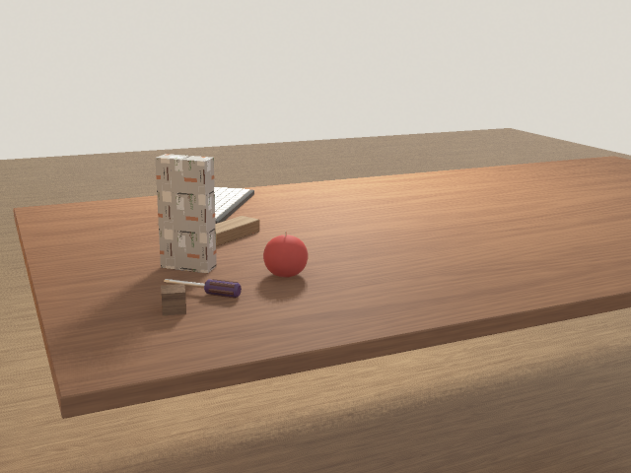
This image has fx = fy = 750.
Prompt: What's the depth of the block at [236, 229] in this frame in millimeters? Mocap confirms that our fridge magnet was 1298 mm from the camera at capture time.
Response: Around 1518 mm.

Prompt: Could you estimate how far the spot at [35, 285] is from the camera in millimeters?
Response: Around 1262 mm.

